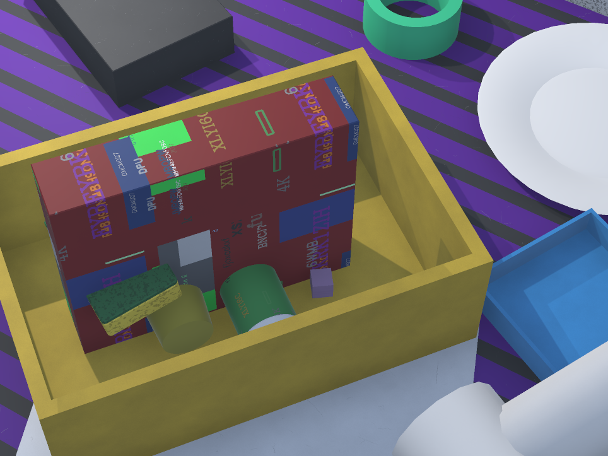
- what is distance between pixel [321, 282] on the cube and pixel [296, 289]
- 3 cm.
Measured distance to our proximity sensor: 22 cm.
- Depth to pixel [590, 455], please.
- 70.2 cm.
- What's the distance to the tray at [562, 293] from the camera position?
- 114.9 cm.
